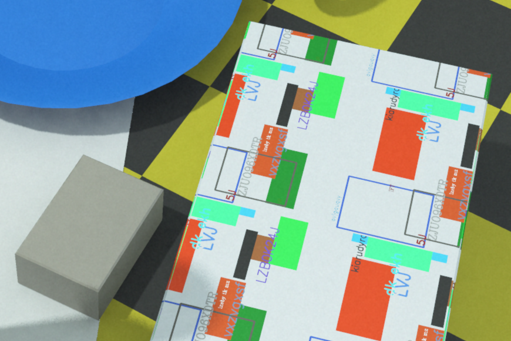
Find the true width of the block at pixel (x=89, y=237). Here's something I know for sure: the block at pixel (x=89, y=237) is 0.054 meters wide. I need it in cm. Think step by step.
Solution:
Real size = 5.4 cm (as stated)
Answer: 5.4 cm
